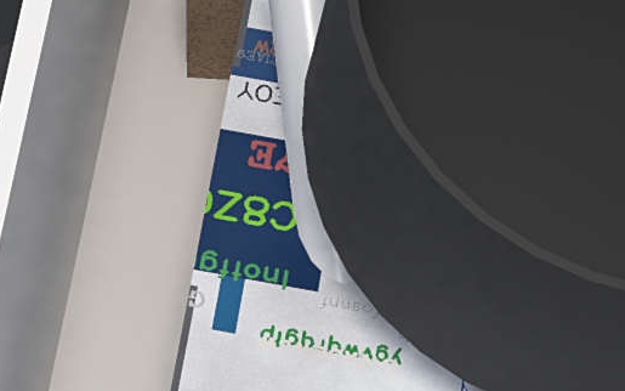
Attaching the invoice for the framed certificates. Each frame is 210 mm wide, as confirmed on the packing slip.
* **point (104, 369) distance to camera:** 1208 mm
